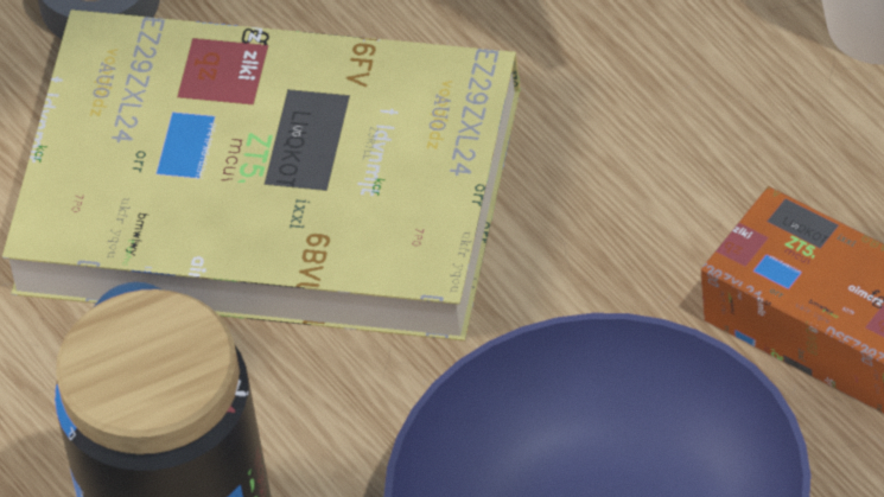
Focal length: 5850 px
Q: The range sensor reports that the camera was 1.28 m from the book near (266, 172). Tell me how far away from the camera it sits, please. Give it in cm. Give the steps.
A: Distance from the camera = 128.0 cm (given)
There's nothing to calculate: the depth is 128.0 cm.
